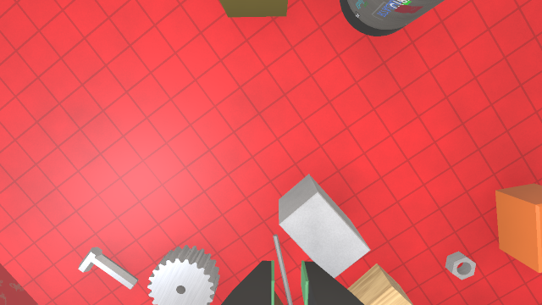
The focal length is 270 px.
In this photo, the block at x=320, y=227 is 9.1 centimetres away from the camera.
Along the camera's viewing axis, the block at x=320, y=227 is 9.1 centimetres out.
